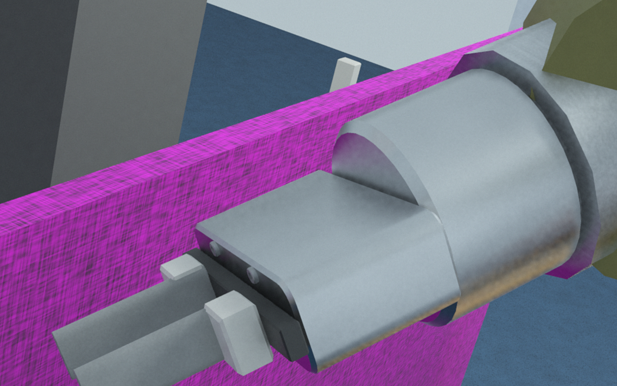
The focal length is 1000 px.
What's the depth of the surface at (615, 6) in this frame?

29.6 cm

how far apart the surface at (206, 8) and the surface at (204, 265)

561.6 cm

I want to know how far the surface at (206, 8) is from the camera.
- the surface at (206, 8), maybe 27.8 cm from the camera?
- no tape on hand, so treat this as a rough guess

580.4 cm

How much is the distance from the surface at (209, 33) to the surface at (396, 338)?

438.3 cm

